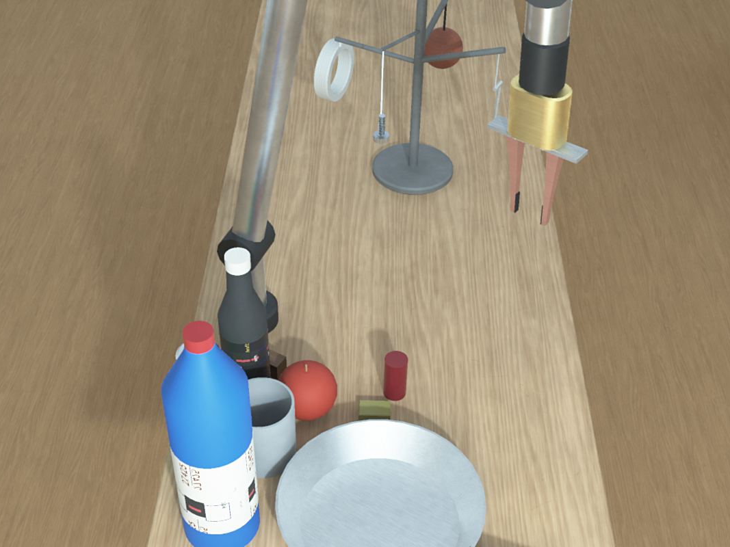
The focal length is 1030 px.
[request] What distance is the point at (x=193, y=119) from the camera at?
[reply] 2.969 meters.
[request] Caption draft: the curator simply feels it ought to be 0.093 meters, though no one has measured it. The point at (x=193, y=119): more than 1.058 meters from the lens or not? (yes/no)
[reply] Yes.
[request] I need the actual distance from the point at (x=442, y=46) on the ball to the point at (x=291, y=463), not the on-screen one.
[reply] 0.759 meters.
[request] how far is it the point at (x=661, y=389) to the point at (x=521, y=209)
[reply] 0.756 meters.
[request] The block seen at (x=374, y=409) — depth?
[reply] 1.322 meters.
